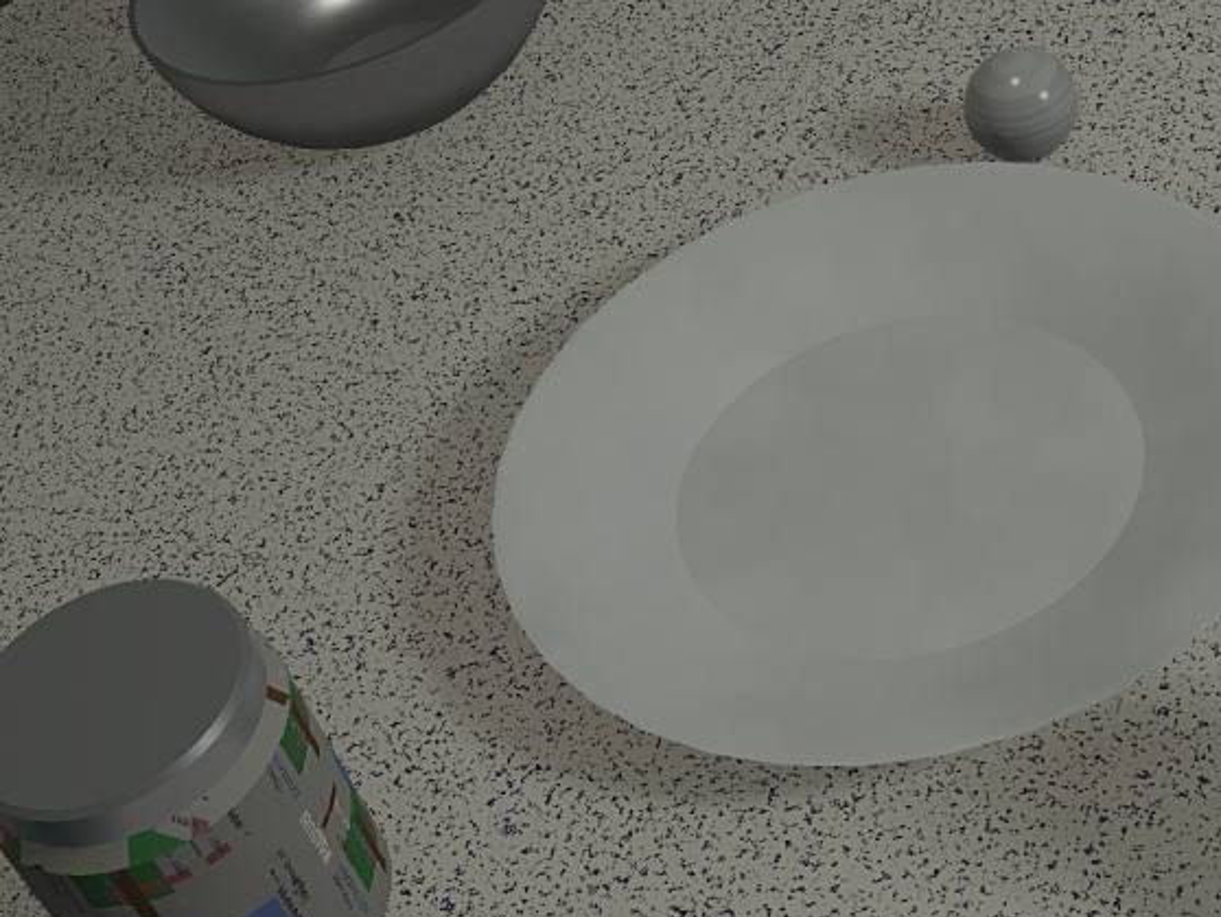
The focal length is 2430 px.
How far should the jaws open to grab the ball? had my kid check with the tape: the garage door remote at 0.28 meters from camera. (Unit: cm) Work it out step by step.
Distance from the camera ≈ 83.1 cm
Edge pixels: (980, 144), (1061, 64)
Size in pixels = √((1061 - 980)² + (144 - 64)²) = 114 px
True size = distance from the camera × size in pixels / focal length = 83.1 × 114 / 2430 = 3.9 cm
